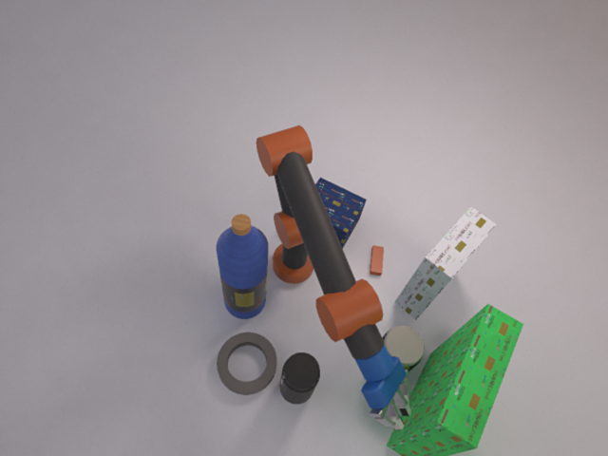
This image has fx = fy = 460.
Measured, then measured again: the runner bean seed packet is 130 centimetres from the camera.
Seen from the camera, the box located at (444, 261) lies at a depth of 81.6 centimetres.
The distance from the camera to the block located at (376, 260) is 103 centimetres.
